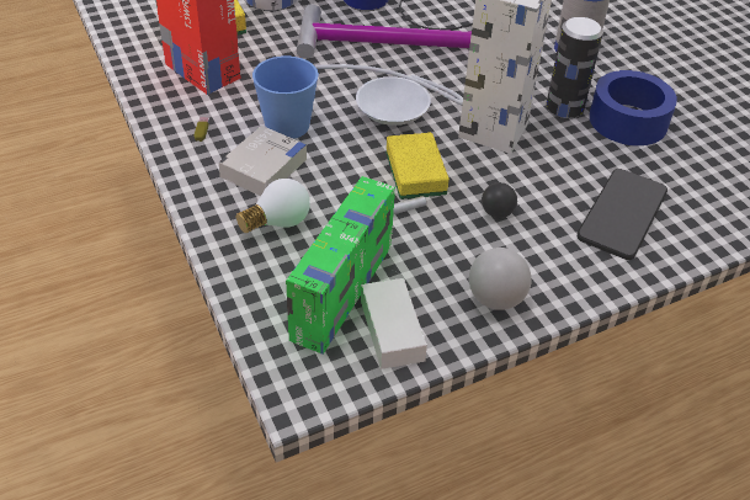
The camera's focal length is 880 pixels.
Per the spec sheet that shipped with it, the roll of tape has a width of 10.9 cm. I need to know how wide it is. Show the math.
Real size ≈ 10.9 cm (given)
There's nothing to calculate: the width is 10.9 cm.
